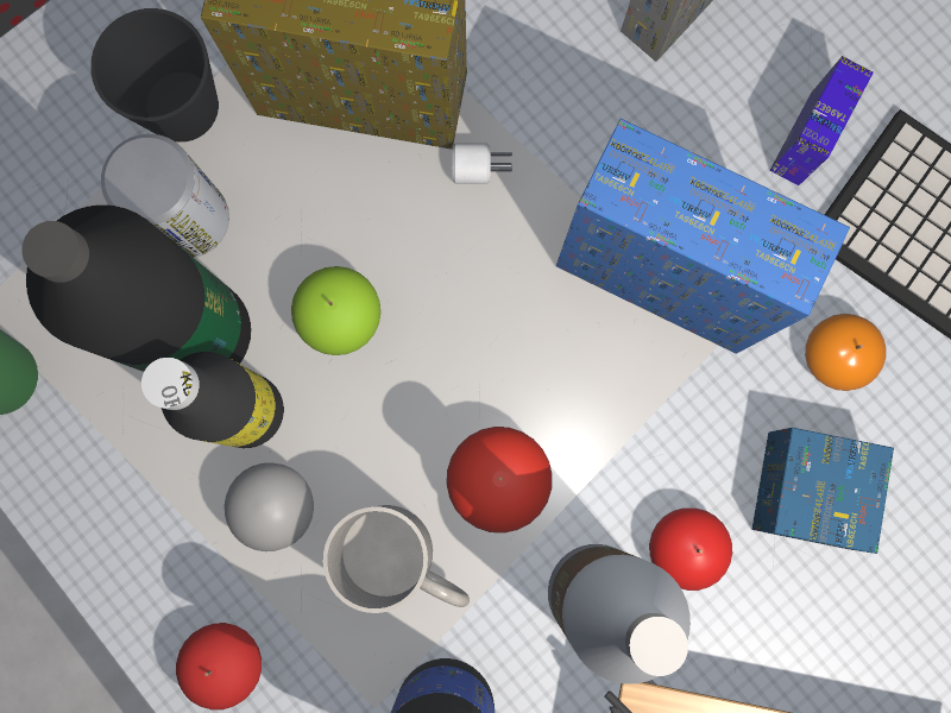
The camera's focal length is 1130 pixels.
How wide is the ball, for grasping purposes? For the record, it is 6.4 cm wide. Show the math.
Physical size = 6.4 cm (as stated)
So the width is 6.4 cm.
